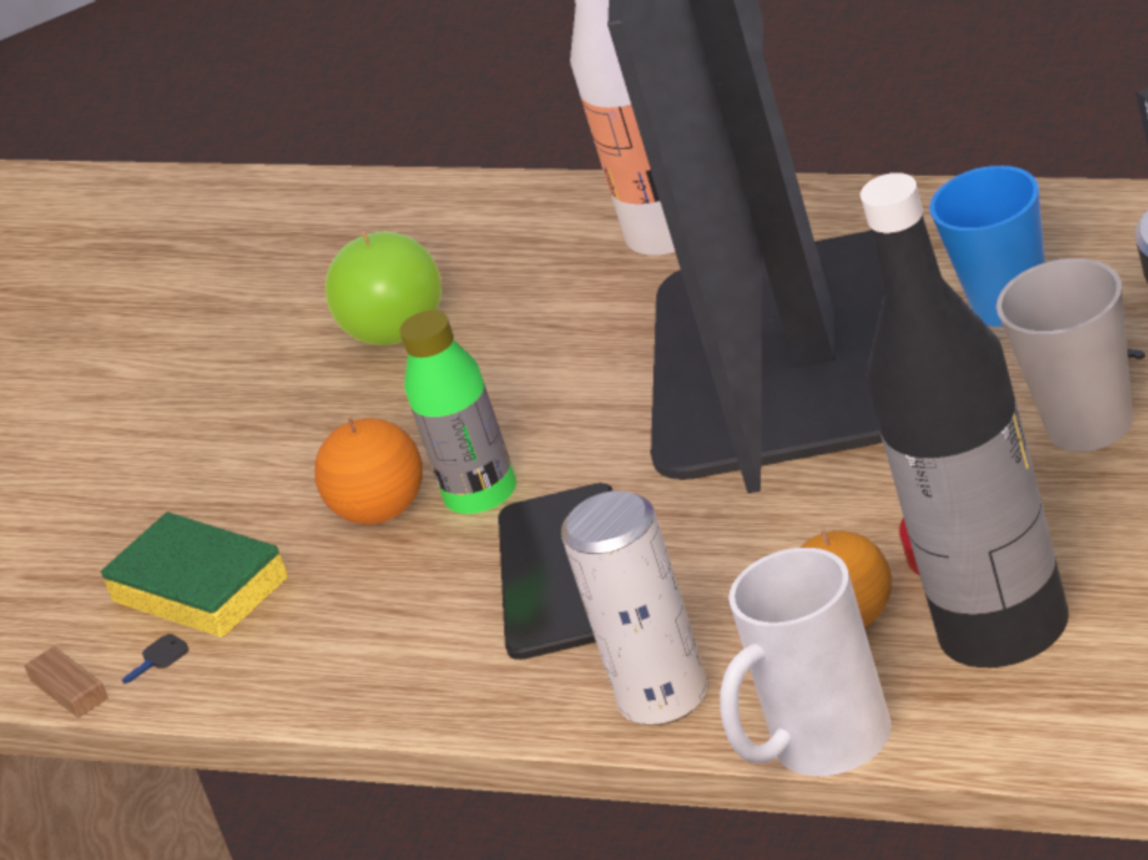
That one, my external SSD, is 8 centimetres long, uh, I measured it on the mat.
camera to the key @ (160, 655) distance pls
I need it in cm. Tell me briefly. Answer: About 287 centimetres from the camera.
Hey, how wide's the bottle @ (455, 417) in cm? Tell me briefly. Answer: About 5 centimetres.
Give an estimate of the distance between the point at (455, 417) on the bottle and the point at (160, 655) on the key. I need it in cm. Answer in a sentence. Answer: I'd say 23 centimetres.
